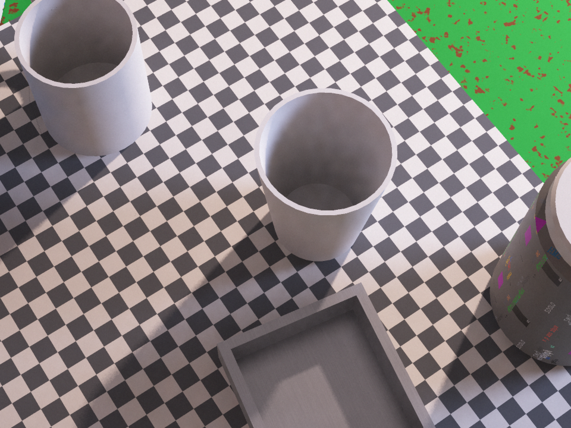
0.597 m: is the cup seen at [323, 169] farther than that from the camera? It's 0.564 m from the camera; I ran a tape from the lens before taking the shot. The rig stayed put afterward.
Nope
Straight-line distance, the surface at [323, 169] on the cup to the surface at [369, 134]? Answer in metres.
0.054
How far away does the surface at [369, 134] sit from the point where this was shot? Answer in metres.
0.517
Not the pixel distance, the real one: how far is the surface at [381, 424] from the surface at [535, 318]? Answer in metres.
0.096
